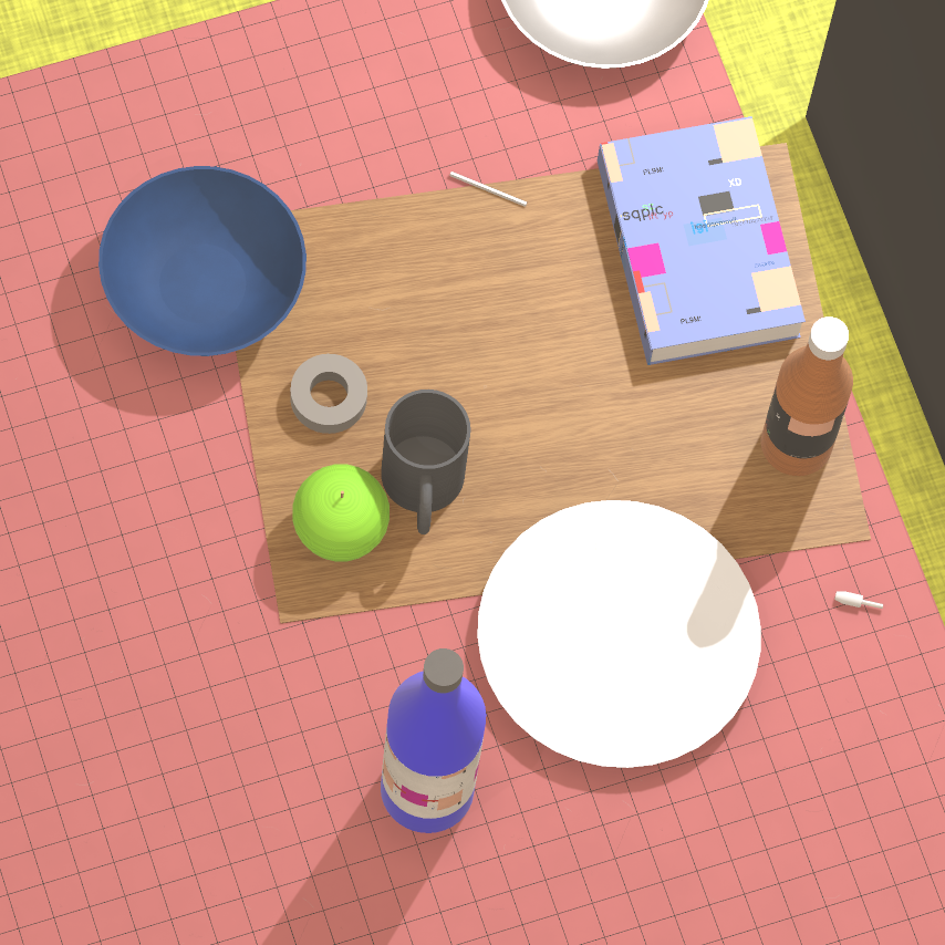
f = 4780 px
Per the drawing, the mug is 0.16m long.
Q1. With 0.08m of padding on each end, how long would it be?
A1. 0.32m

